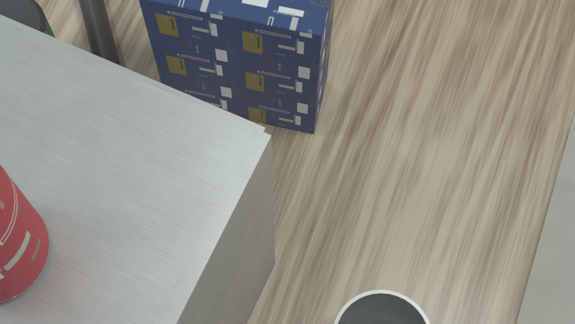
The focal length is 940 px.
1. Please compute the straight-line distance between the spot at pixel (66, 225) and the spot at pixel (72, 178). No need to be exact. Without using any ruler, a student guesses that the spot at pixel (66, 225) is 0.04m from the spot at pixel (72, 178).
As the crow flies, the spot at pixel (66, 225) to the spot at pixel (72, 178) is 0.03m.
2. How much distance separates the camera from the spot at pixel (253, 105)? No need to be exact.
The spot at pixel (253, 105) is at a depth of 0.9m.
